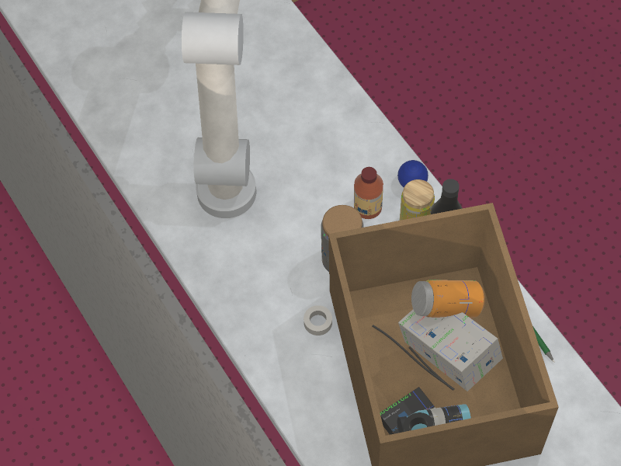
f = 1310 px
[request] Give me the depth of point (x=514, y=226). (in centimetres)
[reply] 339 centimetres
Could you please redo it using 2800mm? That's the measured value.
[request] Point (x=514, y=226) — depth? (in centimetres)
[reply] 280 centimetres
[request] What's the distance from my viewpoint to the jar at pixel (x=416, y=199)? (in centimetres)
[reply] 204 centimetres
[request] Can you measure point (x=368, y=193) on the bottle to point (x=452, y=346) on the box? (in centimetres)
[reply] 32 centimetres
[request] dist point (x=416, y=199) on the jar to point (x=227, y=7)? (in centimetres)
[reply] 42 centimetres
